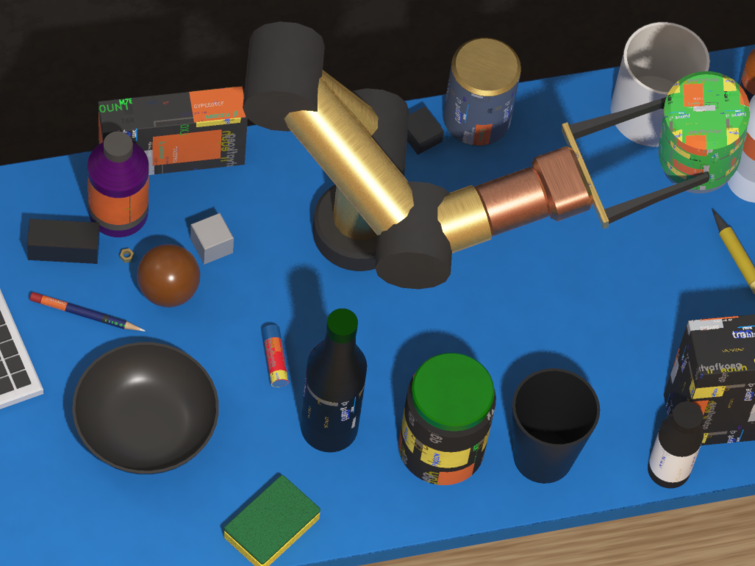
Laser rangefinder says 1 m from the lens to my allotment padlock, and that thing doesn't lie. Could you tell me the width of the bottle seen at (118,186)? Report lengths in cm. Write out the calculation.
Depth ≈ 327.7 cm
Edges: (87, 184), (148, 184)
Span in pixels = 148 − 87 = 61 px
Focal length ≈ 3140 px
Real span = depth × span in pixels / focal length = 327.7 × 61 / 3140 = 6.4 cm
